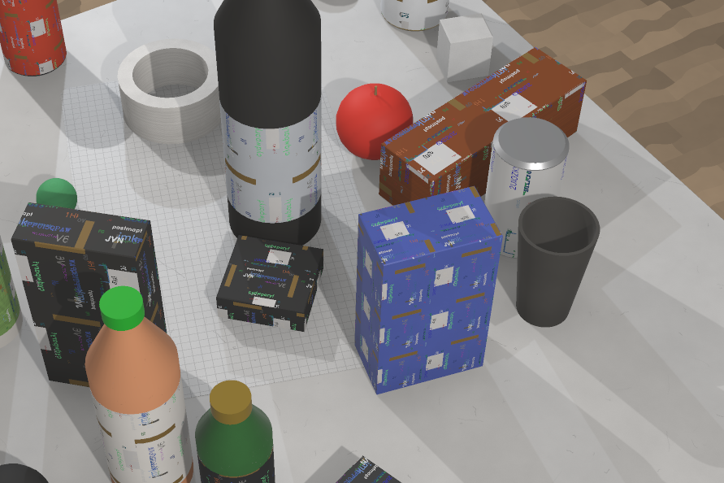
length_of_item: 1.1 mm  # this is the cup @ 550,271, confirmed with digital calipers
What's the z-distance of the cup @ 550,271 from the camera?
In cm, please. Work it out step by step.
1.1 mm can't be right, so I'll go by the picture.
Real span: about 11.6 cm
Opposite edges: (556, 325), (559, 197)
Span in the image = sqrt((559 - 556)^2 + (325 - 197)^2) = 128 px
Focal length: about 1310 px
Distance = focal length * real span / span in the image = 1310 * 11.6 / 128 = 118.7 cm
